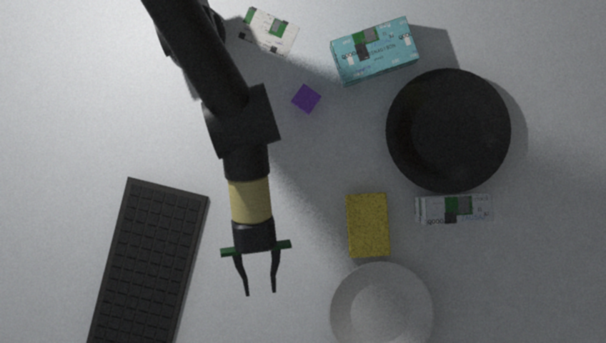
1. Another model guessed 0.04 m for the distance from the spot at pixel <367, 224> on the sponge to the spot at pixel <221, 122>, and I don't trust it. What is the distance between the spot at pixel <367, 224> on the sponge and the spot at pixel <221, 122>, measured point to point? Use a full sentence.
The vector from the spot at pixel <367, 224> on the sponge to the spot at pixel <221, 122> has a length of 0.43 m.
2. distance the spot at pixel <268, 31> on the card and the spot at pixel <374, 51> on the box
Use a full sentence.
Taking depth into account, the spot at pixel <268, 31> on the card and the spot at pixel <374, 51> on the box are 0.18 m apart.
